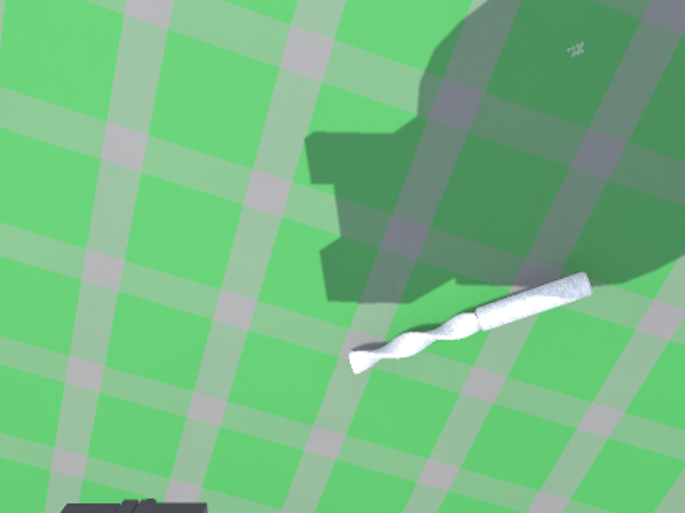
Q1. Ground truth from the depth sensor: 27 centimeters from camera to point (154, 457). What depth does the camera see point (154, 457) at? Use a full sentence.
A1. The distance from the camera to point (154, 457) is 27 centimeters.

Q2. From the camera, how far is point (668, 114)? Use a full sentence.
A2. The camera is separated from point (668, 114) by 19.8 centimeters.

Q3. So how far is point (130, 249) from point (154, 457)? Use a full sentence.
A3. The 3D distance between point (130, 249) and point (154, 457) comes to 8.3 centimeters.

